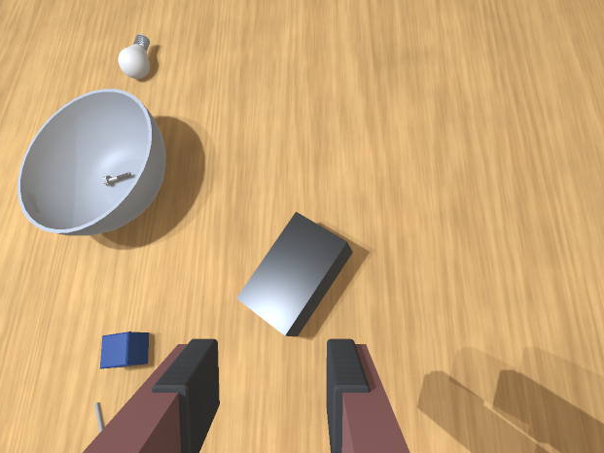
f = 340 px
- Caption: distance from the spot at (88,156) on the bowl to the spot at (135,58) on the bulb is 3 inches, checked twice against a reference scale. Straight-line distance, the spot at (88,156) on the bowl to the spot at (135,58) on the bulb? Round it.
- 3 inches
